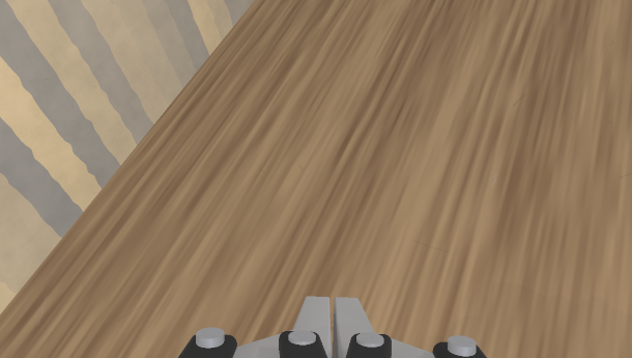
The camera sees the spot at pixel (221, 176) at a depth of 32.9 cm.
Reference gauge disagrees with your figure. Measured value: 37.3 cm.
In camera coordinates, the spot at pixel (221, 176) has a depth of 37.3 cm.
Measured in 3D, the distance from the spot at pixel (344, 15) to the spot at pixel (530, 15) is 15.4 cm.
